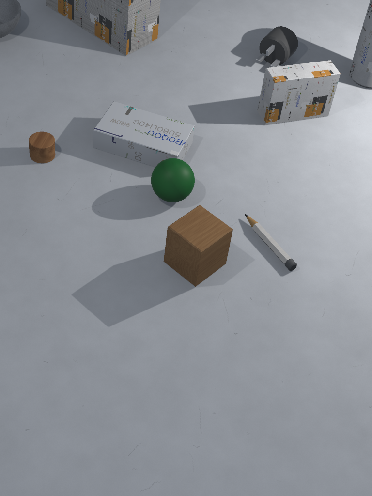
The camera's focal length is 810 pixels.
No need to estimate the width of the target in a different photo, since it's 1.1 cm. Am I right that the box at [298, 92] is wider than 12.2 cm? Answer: No
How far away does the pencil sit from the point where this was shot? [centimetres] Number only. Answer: 86.3
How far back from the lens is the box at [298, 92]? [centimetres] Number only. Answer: 98.8
